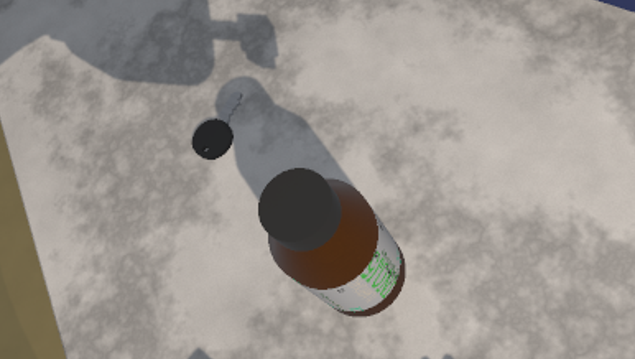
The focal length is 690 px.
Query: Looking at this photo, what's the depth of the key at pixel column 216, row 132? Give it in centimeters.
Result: 41.5 cm, roughly.
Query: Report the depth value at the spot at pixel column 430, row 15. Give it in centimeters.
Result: It's 40.4 cm away.
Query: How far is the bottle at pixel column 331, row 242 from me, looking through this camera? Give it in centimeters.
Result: Somewhere near 27.4 cm.
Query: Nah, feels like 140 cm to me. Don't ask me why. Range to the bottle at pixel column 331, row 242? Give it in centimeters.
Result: I'd say 27.4 cm.
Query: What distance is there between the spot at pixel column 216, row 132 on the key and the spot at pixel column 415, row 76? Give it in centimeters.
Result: The distance is about 12.2 cm.
